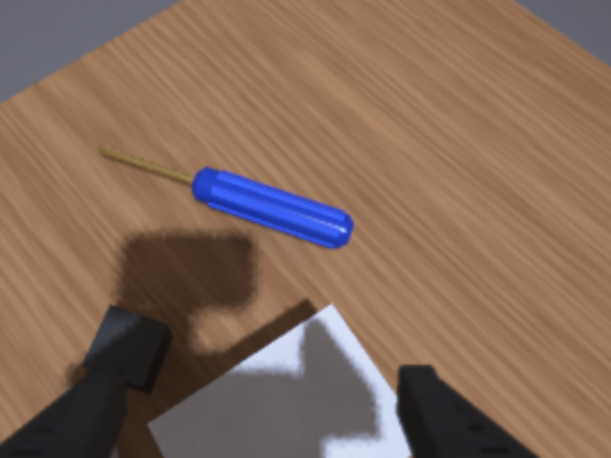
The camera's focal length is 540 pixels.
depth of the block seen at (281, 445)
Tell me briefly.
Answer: It's roughly 6.8 inches from the lens.
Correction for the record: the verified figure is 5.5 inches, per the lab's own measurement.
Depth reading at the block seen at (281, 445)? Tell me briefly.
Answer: 5.5 inches, as you mentioned.
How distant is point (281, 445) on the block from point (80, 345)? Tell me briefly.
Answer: It comes to 3 inches.
